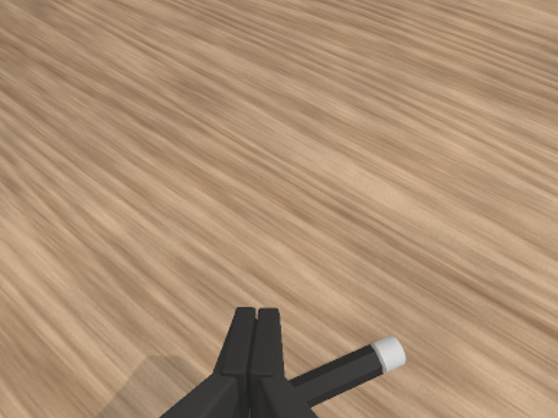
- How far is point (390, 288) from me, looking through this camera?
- Close to 134 millimetres.
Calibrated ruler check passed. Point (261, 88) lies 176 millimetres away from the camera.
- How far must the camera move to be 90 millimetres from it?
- That comes to 86 millimetres.
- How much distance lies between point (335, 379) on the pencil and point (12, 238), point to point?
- Straight line: 142 millimetres.
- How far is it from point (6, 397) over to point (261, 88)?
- It comes to 161 millimetres.
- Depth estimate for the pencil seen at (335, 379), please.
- Depth: 116 millimetres.
